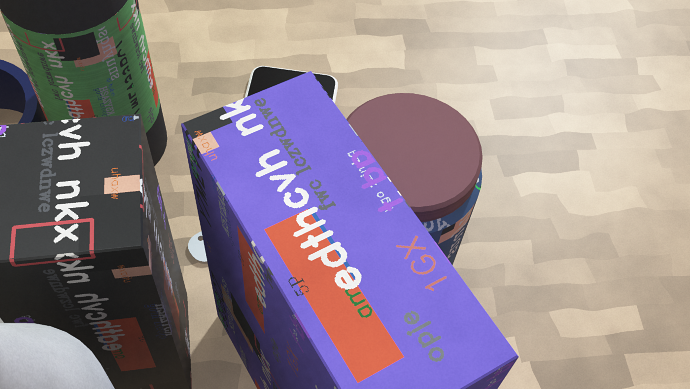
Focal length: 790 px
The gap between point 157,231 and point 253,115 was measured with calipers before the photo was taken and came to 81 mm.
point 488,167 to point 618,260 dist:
114 mm
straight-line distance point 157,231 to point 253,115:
81 mm
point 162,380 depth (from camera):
448 mm
